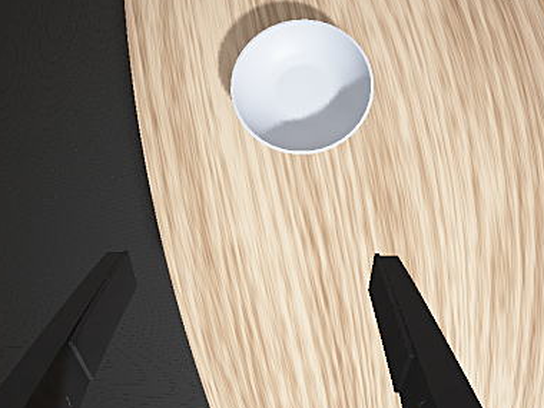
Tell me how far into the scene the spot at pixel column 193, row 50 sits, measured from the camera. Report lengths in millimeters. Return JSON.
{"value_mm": 414}
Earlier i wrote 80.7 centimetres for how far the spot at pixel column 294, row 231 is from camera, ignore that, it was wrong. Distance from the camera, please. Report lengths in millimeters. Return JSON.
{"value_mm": 409}
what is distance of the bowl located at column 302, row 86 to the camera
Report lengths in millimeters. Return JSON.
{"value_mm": 394}
